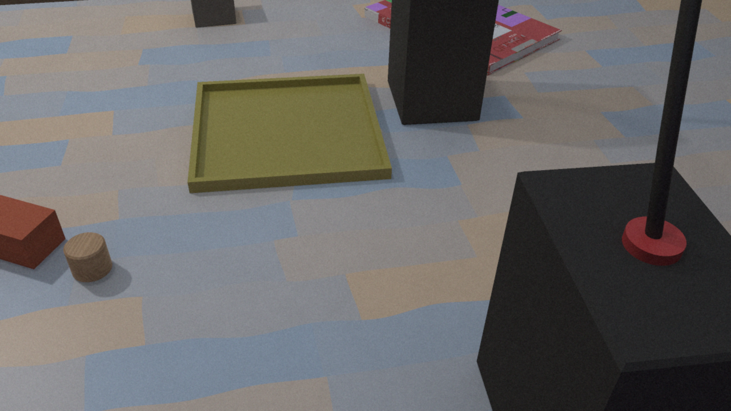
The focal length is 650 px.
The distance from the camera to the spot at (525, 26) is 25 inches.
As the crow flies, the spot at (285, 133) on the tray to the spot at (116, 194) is 5 inches.
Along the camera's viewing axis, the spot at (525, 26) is 25 inches out.
